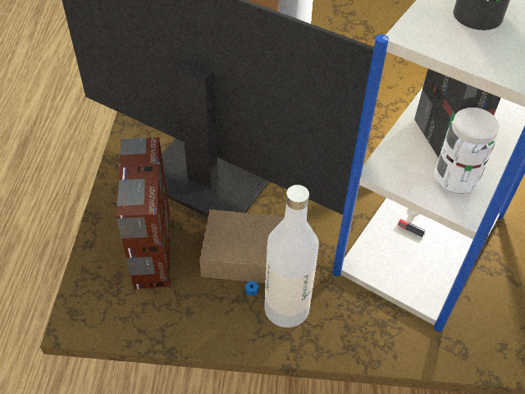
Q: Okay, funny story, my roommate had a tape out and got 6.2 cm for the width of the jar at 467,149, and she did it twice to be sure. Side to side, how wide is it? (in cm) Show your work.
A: Real size ≈ 6.2 cm (your figure)
Answer: 6.2 cm
